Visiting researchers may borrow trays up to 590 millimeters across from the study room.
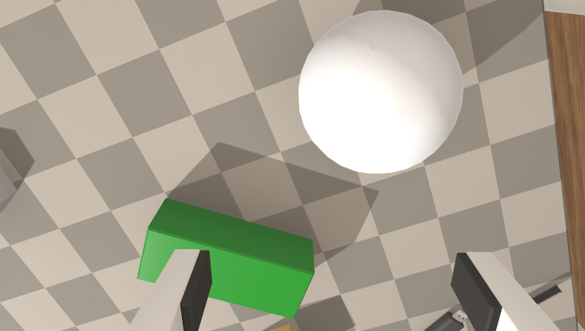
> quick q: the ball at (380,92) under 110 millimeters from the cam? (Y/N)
N
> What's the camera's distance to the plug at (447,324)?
255 millimeters
